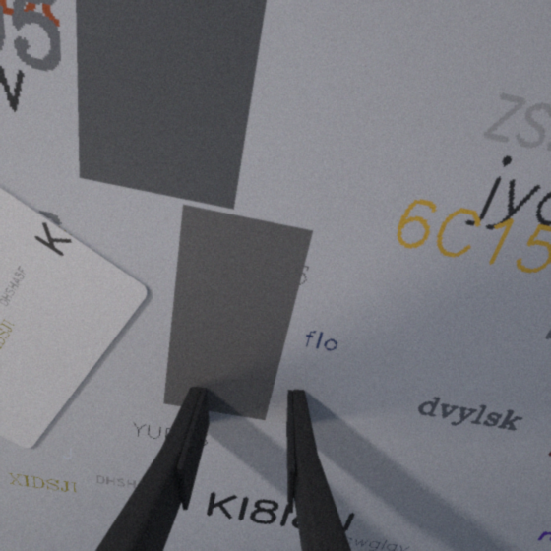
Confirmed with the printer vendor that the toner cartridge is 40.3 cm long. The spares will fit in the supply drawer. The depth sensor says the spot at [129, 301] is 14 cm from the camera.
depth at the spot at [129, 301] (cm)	14
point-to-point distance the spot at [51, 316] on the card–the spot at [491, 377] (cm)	19.4
